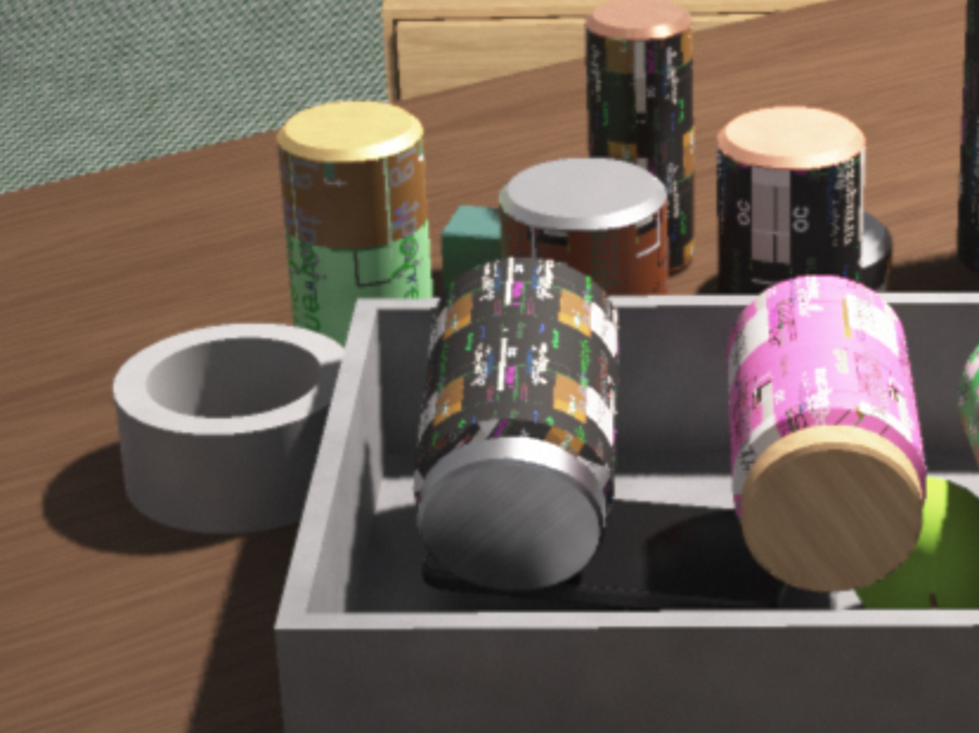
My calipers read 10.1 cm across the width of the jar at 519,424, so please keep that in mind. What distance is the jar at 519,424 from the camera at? 130.6 cm.
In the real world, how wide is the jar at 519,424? 10.1 cm.
